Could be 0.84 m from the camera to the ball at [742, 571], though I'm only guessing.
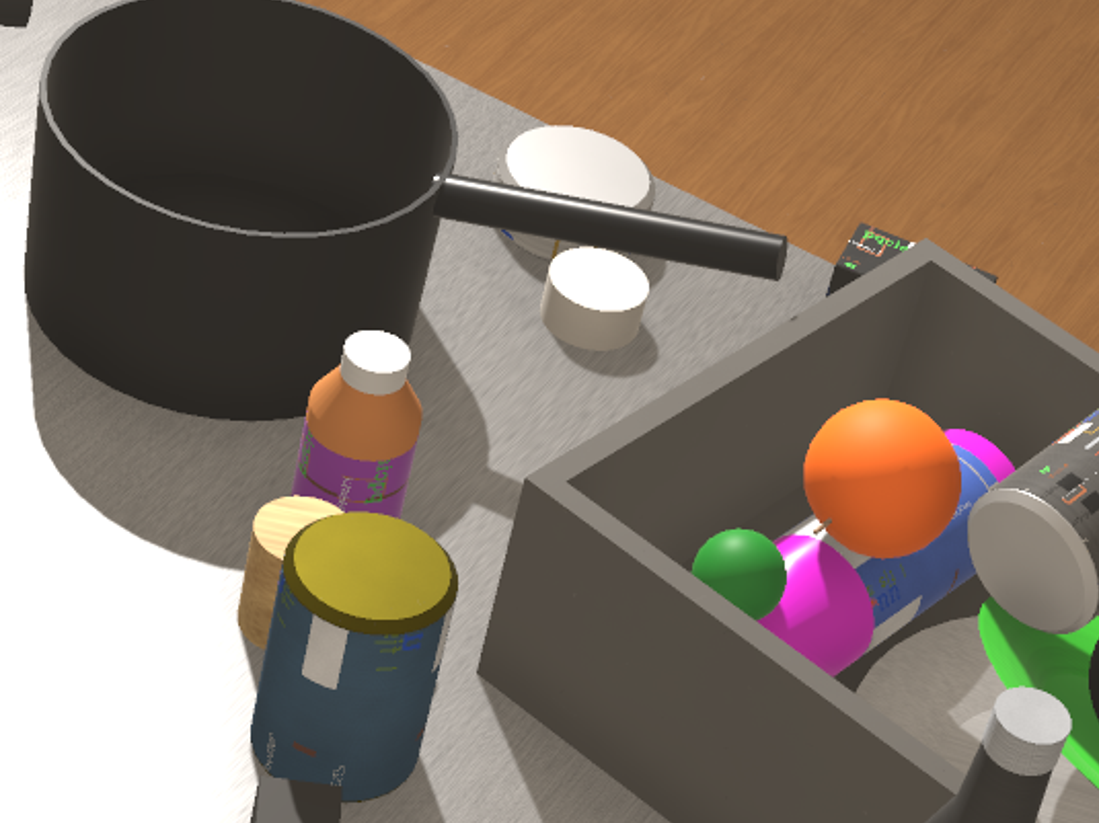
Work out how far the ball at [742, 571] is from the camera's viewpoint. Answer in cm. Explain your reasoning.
Actual size ≈ 4.0 cm
Edge pixels: (709, 540), (781, 595)
Size in the image = √((781 - 709)² + (595 - 540)²) = 91 px
Focal length ≈ 3470 px
Depth = focal length · actual size / size in the image = 3470 · 4.0 / 91 = 152.5 cm
